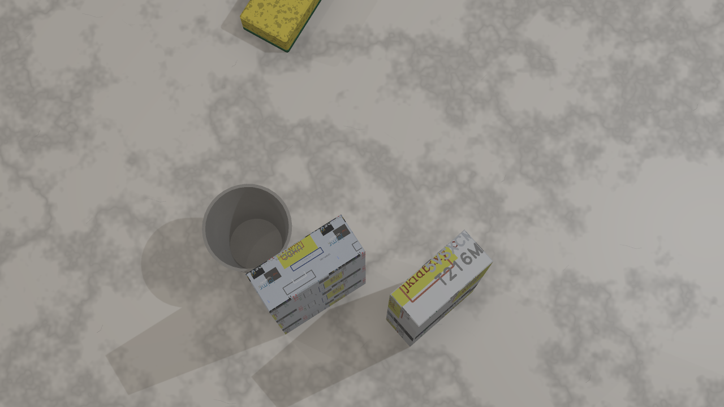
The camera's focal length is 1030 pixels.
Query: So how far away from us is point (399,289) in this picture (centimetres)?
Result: 84 centimeters
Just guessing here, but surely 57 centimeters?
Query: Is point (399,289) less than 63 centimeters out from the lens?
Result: no
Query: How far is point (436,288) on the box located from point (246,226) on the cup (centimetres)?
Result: 26 centimeters
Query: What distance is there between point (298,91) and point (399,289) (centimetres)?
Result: 31 centimeters
